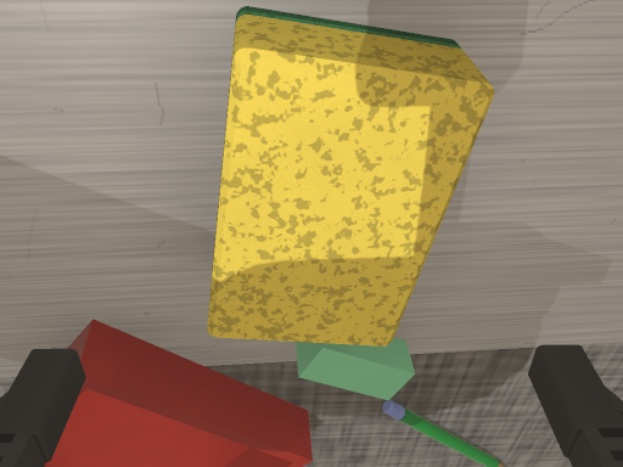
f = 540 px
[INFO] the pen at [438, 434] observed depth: 29 centimetres
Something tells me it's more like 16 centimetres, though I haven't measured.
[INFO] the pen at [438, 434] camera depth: 29 centimetres
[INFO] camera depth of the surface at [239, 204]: 15 centimetres
